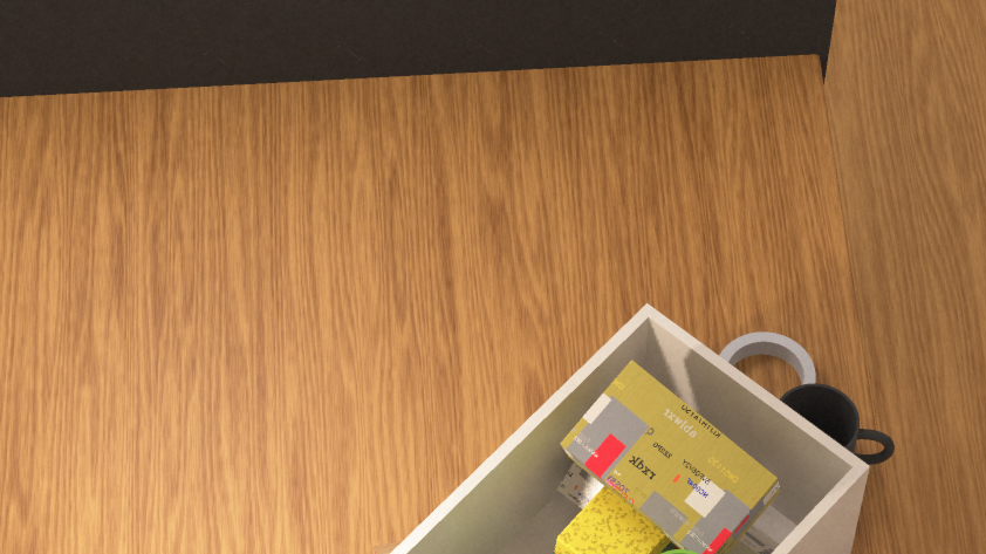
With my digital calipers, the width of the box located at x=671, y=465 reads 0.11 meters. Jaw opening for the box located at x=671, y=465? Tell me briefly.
0.11 meters wide.
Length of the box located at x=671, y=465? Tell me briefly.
0.19 meters.
